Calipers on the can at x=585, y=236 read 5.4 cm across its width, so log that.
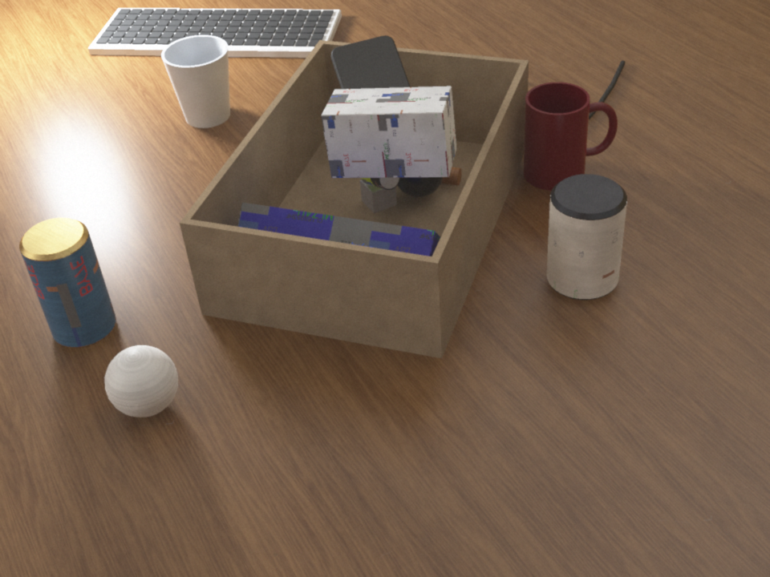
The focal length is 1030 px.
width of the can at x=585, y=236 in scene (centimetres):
5.4
